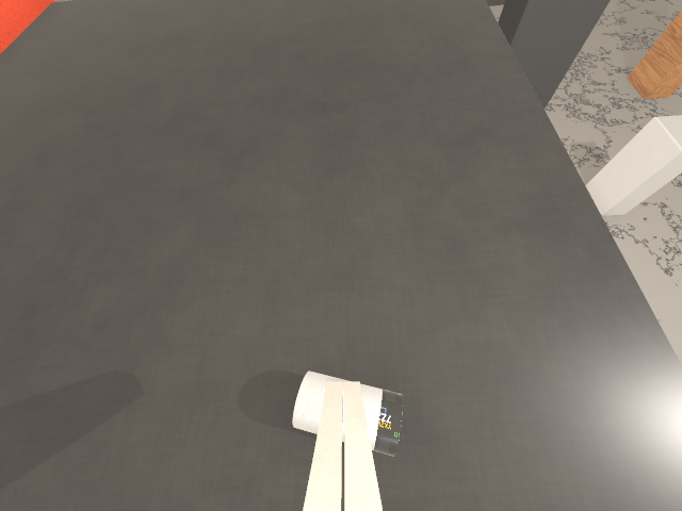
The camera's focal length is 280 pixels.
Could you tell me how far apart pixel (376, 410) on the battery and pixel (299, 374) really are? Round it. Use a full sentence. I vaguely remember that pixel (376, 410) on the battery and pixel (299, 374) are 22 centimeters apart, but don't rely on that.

Taking depth into account, pixel (376, 410) on the battery and pixel (299, 374) are 7 centimeters apart.

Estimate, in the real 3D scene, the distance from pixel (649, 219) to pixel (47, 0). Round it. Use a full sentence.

Measured point to point, pixel (649, 219) and pixel (47, 0) are 208 centimeters apart.

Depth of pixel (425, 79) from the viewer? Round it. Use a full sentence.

The range from the camera to pixel (425, 79) is 35 centimeters.

